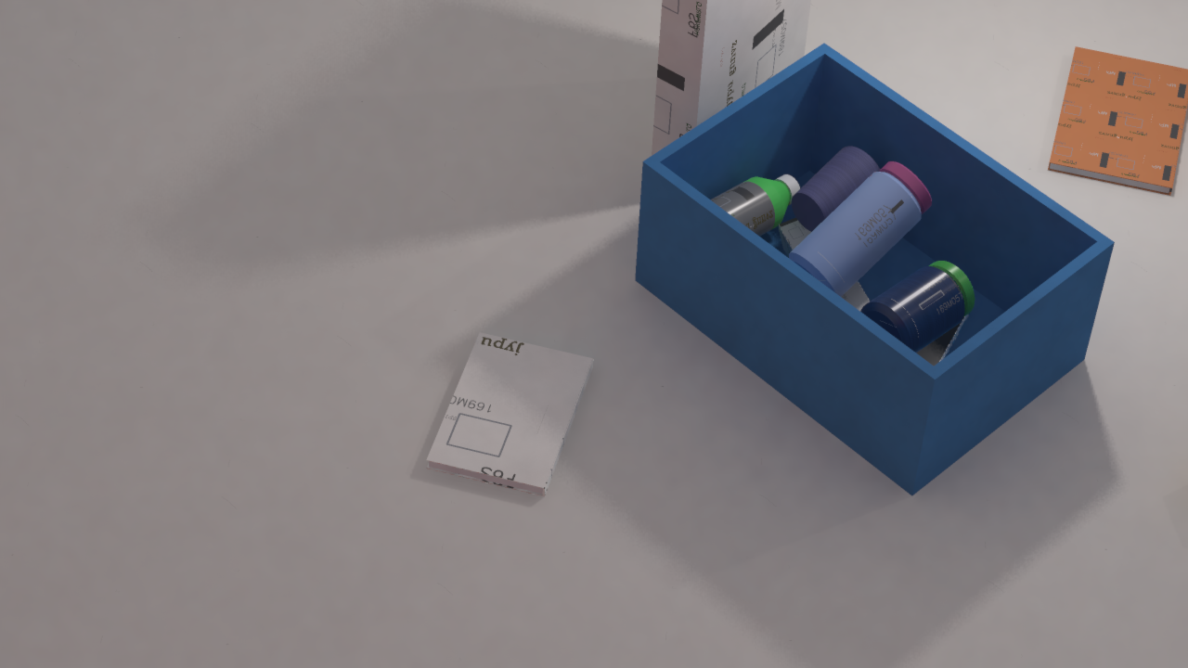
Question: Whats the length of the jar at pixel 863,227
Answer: About 0.14 m

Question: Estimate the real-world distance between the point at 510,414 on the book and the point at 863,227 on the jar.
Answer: About 0.39 m

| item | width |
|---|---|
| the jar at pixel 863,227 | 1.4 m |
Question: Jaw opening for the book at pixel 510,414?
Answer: About 0.12 m

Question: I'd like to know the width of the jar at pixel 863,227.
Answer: It looks closer to 0.06 m, so I'd double-check that 1.4 m.

